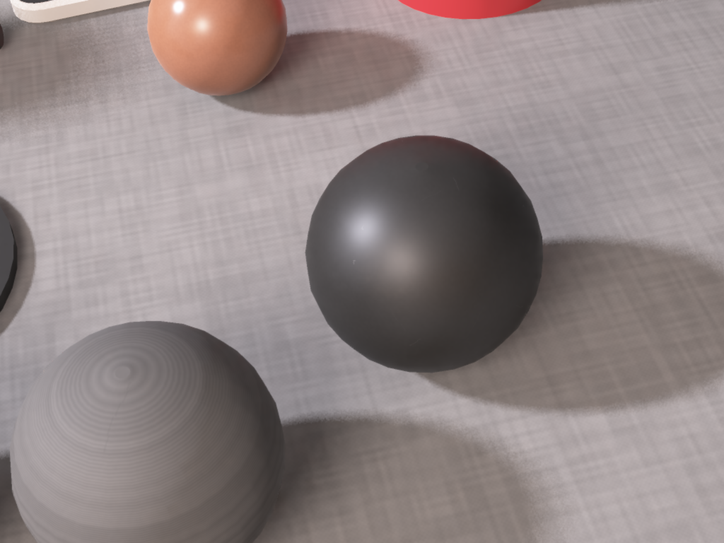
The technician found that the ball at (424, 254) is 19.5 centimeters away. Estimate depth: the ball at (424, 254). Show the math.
Distance ≈ 19.5 cm (as stated)
No estimate is needed, so the answer is 19.5 cm.
